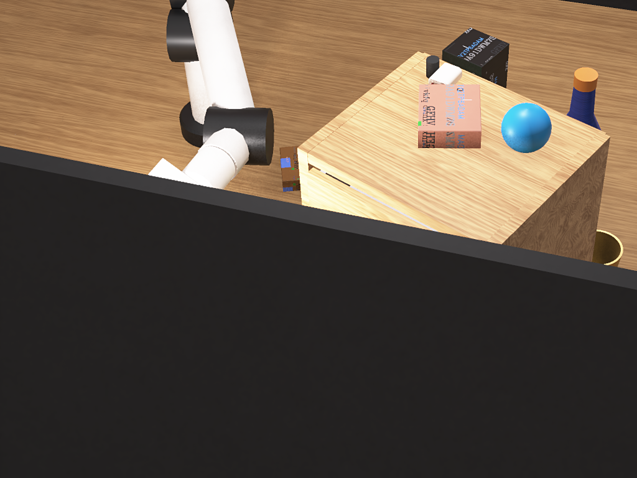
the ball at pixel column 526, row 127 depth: 1.37 meters.
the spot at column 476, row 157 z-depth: 1.41 meters.
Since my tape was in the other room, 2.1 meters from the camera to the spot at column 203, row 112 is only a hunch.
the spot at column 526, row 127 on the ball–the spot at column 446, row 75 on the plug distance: 0.16 meters.
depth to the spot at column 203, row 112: 1.96 meters.
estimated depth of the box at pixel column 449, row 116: 1.43 meters.
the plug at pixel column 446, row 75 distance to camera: 1.49 meters.
